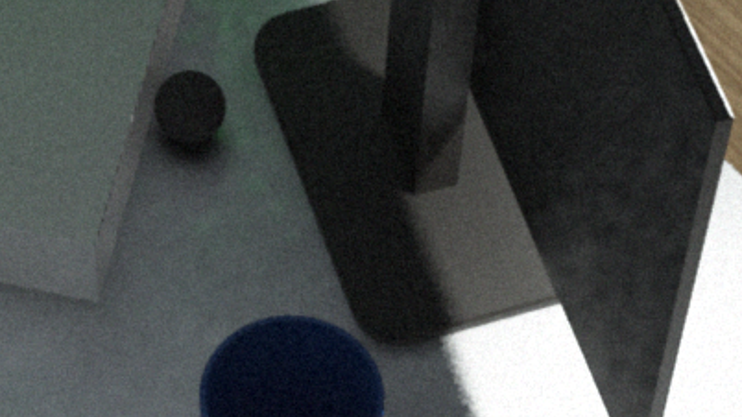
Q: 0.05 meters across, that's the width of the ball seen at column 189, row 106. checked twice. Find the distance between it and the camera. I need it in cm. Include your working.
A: Physical size = 5.0 cm (from the question)
Edge pixels: (155, 106), (224, 106)
Size in the image = 224 − 155 = 69 px
Focal length ≈ 3630 px
Depth = focal length × physical size / size in the image = 3630 × 5.0 / 69 = 263.0 cm
